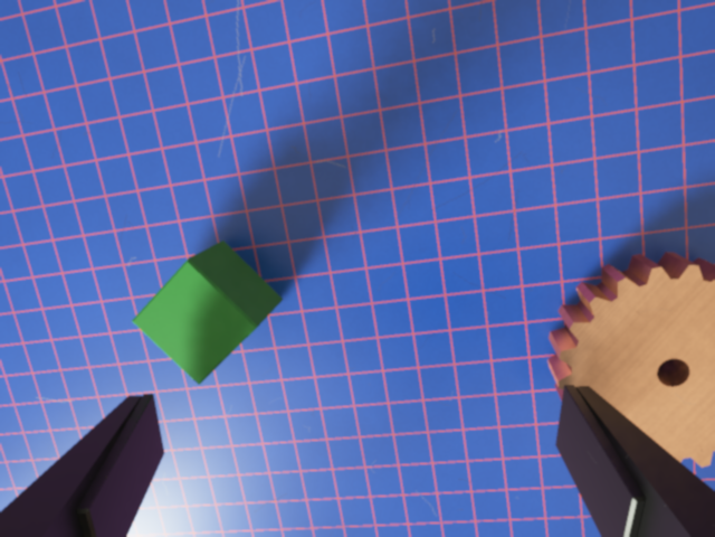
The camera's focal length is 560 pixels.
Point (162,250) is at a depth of 0.154 metres.
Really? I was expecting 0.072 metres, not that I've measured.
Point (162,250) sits 0.154 metres from the camera.
